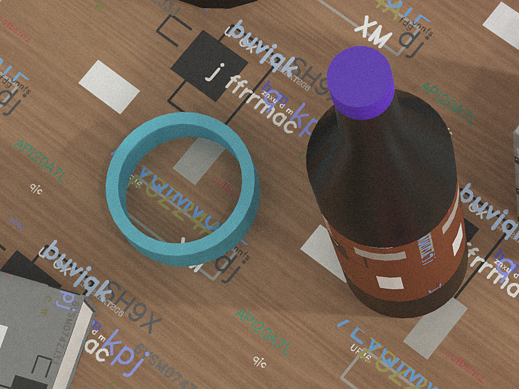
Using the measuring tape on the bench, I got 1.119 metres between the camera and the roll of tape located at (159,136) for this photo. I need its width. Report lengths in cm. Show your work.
Distance from the camera = 111.9 cm, as given
Edge pixels: (122, 231), (245, 145)
Size in pixels = √((245 - 122)² + (231 - 145)²) = 150 px
Focal length ≈ 1990 px
True size = distance from the camera × size in pixels / focal length = 111.9 × 150 / 1990 = 8.4 cm
